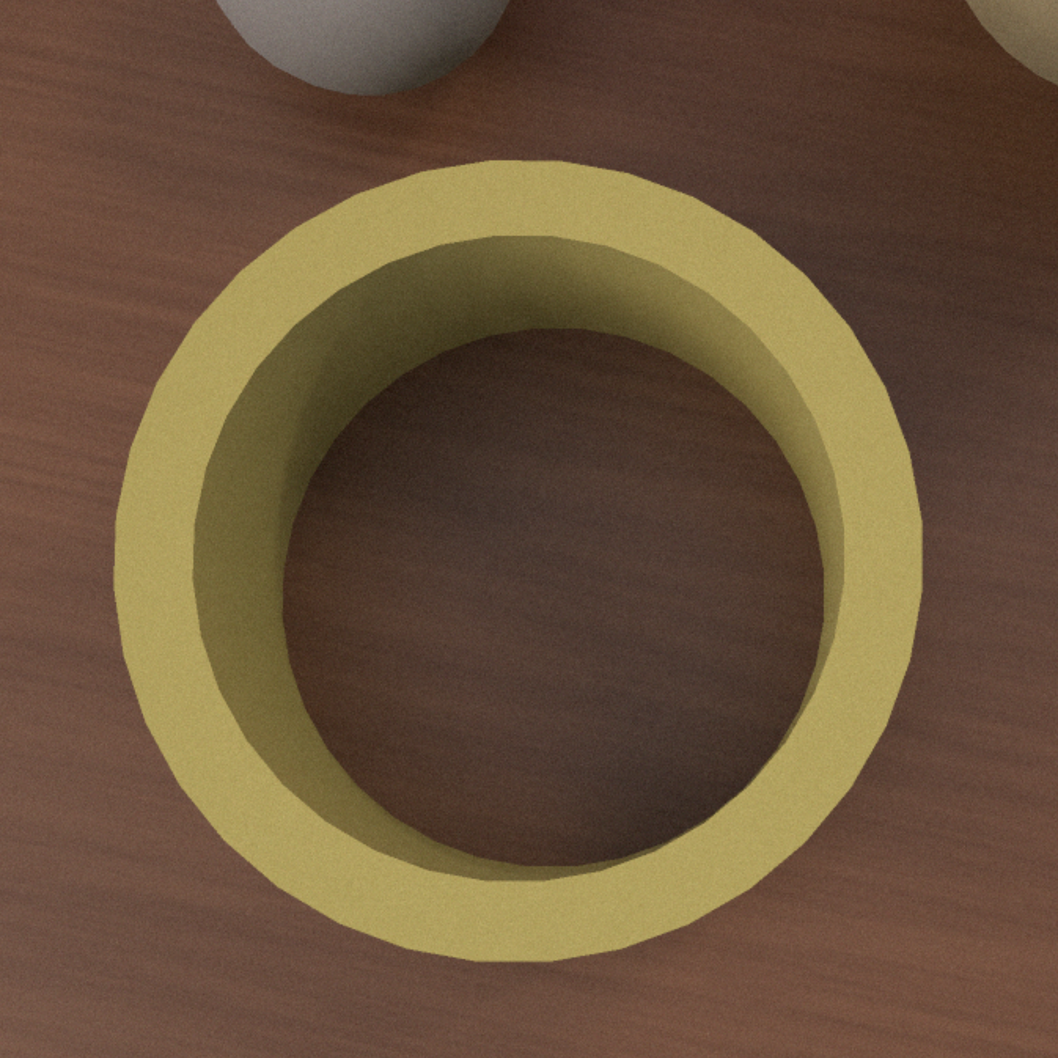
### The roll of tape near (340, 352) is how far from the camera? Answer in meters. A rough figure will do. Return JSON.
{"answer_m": 0.26}

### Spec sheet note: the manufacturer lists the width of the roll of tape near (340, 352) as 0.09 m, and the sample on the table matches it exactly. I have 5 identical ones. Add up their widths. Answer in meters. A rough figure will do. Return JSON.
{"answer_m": 0.45}

